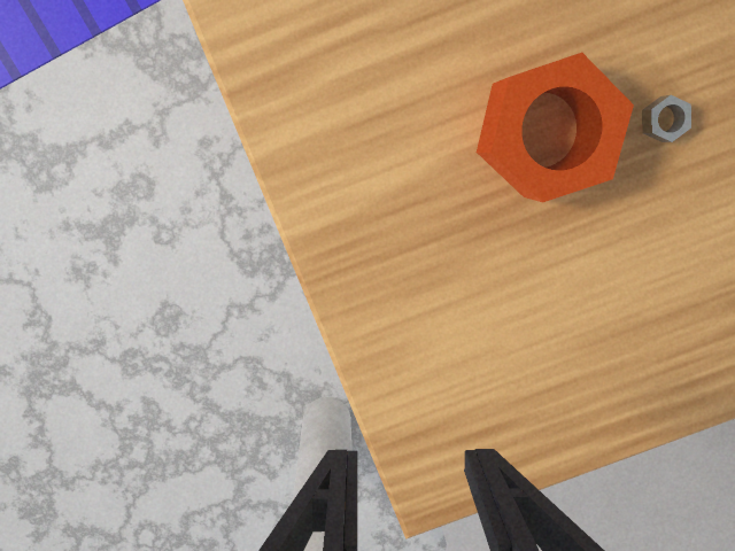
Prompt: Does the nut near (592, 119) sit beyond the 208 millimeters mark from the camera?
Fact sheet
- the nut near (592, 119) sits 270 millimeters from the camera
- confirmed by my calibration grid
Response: yes

